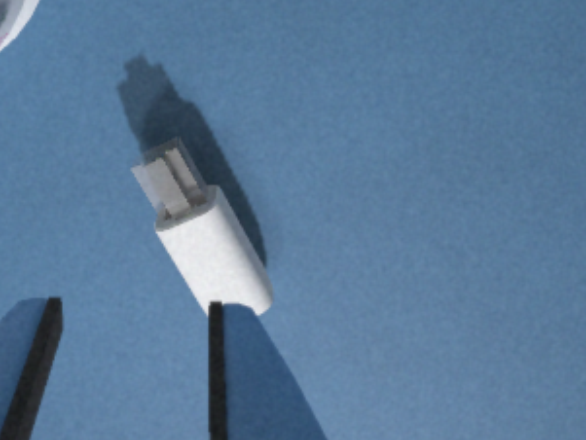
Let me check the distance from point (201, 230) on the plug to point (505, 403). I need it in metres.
It's about 0.101 metres.

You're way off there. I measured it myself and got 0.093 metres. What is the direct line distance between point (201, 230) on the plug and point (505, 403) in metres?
I get 0.093 metres.

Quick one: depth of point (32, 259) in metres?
The depth is 0.155 metres.

